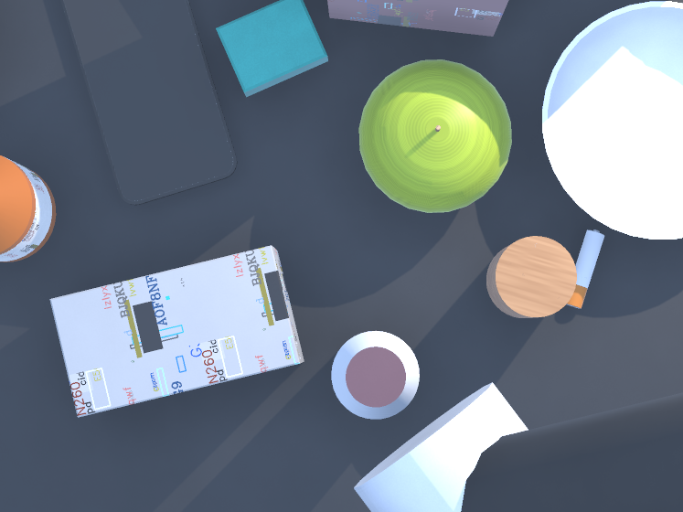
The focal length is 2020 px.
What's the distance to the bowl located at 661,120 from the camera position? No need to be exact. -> Approx. 1.14 metres.
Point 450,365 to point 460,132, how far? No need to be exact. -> Approx. 0.15 metres.
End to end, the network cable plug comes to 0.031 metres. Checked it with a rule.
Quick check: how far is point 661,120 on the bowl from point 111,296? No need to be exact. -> Approx. 0.33 metres.
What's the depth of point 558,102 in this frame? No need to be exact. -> Approx. 1.12 metres.
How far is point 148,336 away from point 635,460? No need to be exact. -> Approx. 0.31 metres.
